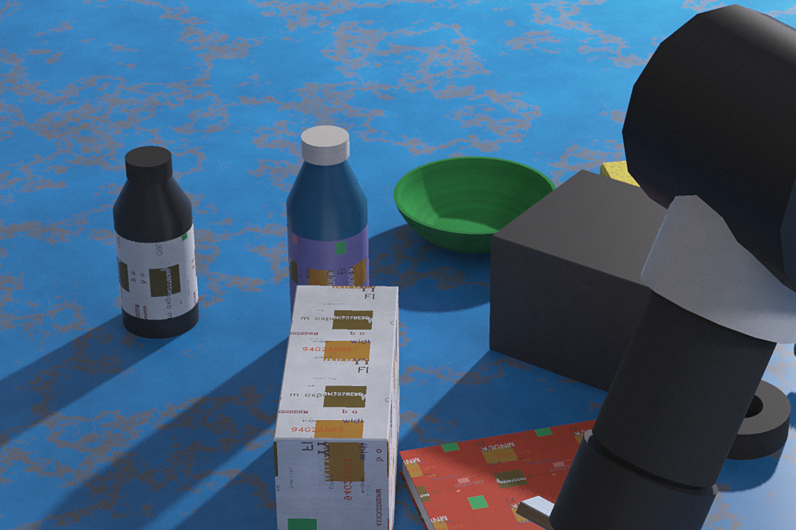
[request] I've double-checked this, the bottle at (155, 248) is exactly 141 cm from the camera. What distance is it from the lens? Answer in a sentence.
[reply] That's given as 141 cm.
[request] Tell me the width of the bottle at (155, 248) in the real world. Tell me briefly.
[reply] 5 cm wide.
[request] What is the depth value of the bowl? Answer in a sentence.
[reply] That's 161 cm.
